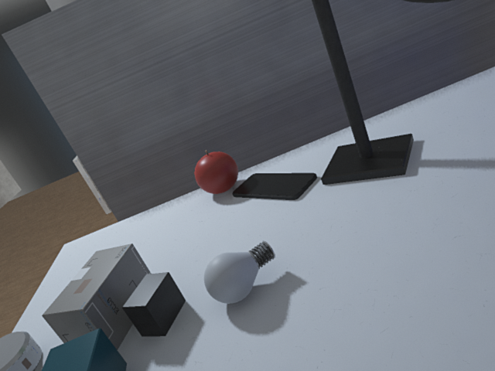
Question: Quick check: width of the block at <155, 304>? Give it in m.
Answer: Approx. 0.06 meters

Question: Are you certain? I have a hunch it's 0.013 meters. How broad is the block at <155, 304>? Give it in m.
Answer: Approx. 0.06 meters

